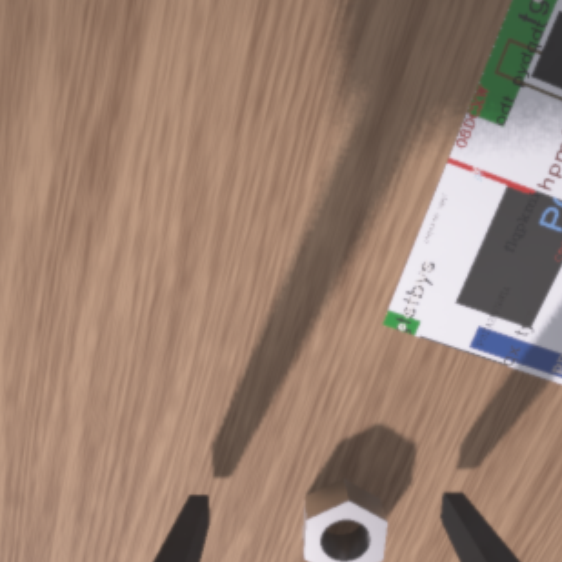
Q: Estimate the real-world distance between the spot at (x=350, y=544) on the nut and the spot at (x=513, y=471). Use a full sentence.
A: Measured in 3D, the distance from the spot at (x=350, y=544) on the nut to the spot at (x=513, y=471) is 6.1 centimetres.
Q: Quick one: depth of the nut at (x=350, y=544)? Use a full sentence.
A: The distance between the lens and the nut at (x=350, y=544) is 14.3 centimetres.
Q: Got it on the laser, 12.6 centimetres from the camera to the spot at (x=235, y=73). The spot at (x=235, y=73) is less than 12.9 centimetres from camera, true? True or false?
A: True.
